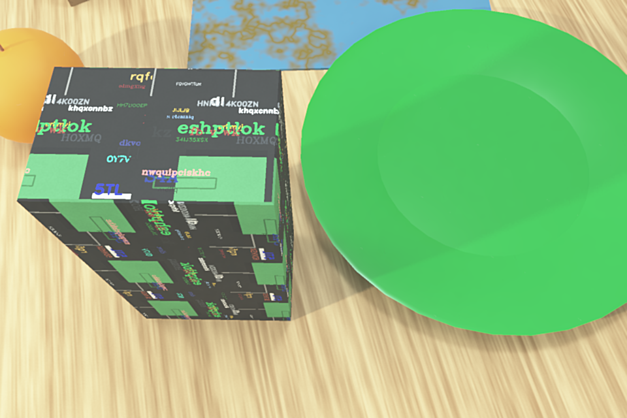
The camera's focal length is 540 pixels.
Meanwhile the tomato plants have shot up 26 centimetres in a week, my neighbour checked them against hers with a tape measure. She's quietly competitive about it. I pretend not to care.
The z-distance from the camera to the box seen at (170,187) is 20 centimetres.
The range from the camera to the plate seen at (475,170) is 40 centimetres.
